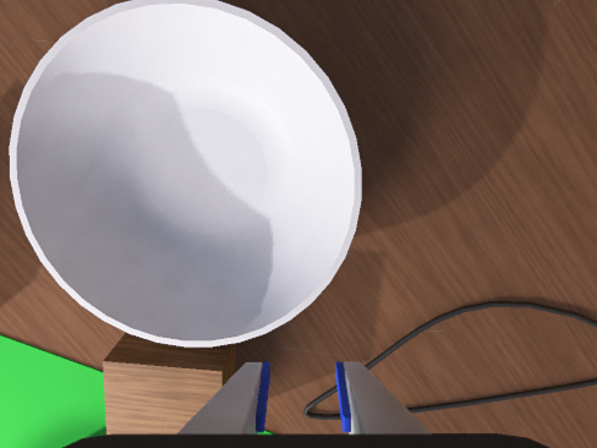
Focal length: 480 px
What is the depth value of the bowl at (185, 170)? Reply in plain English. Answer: The bowl at (185, 170) has a depth from the camera of 0.231 m.
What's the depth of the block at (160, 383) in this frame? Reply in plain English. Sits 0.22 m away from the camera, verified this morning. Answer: The block at (160, 383) has a depth from the camera of 0.22 m.
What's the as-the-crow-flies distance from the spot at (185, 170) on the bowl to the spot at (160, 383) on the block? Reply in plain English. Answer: The direct distance between the spot at (185, 170) on the bowl and the spot at (160, 383) on the block works out to 0.101 m.
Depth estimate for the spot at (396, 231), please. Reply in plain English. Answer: The spot at (396, 231) is at a depth of 0.238 m.
